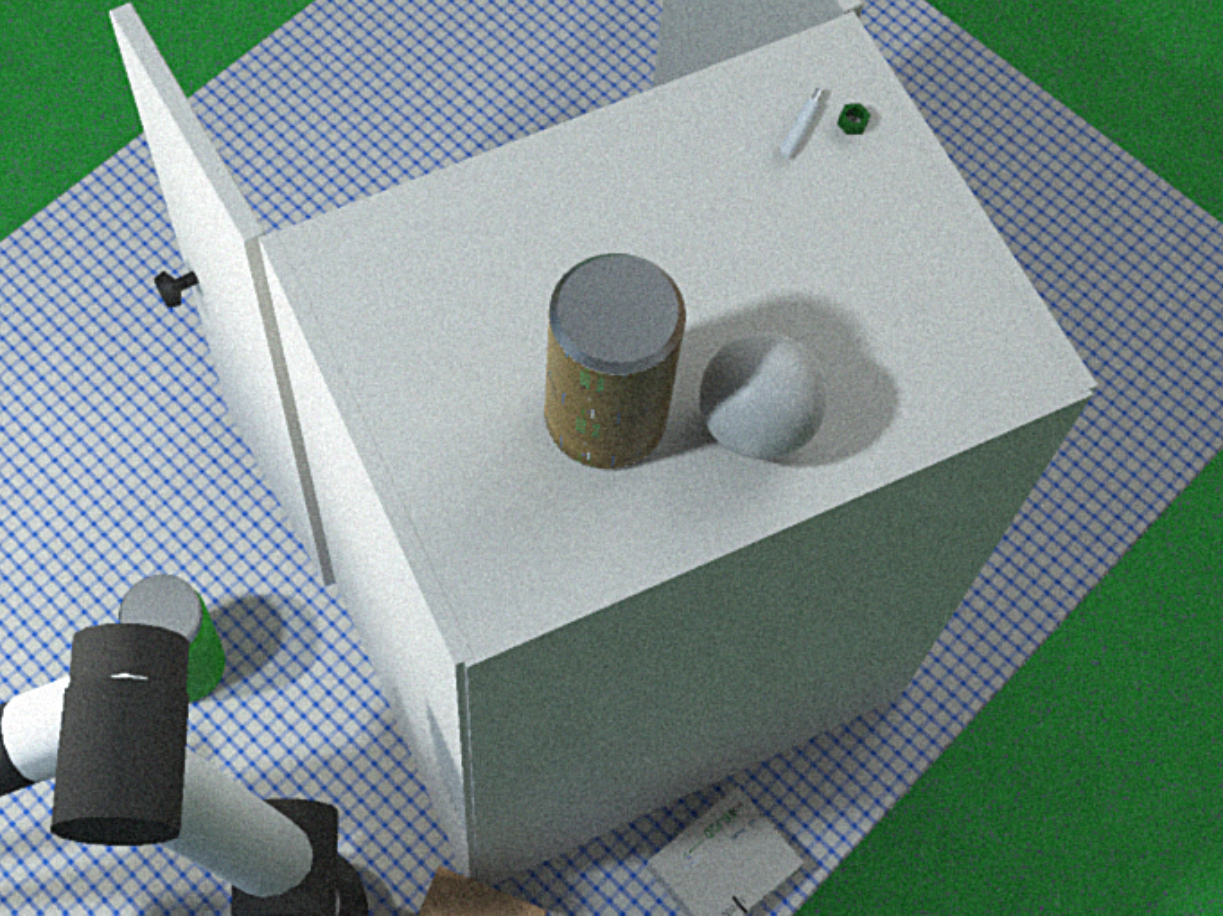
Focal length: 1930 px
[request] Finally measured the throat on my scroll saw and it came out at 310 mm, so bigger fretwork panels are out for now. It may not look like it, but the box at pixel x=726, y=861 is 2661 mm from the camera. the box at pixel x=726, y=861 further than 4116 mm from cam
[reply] nope
